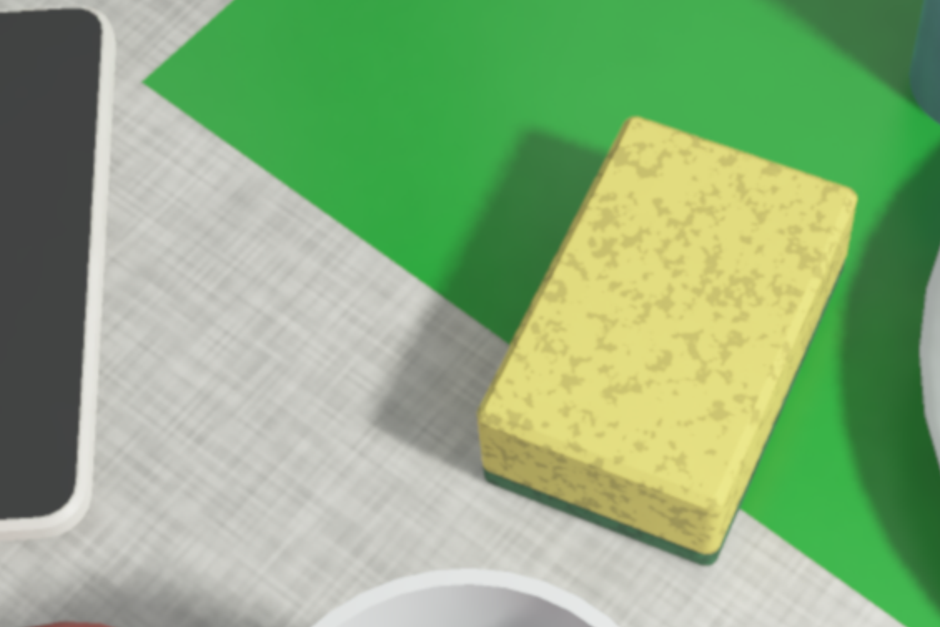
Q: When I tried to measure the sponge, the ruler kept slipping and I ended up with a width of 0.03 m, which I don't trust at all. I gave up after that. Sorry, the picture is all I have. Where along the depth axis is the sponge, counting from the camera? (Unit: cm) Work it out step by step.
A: Real span ≈ 6.1 cm
Endpoints: (542, 281), (791, 389)
Span in the image = √((791 - 542)² + (389 - 281)²) = 271 px
Focal length ≈ 2120 px
Depth = focal length · real span / span in the image = 2120 · 6.1 / 271 = 47.7 cm
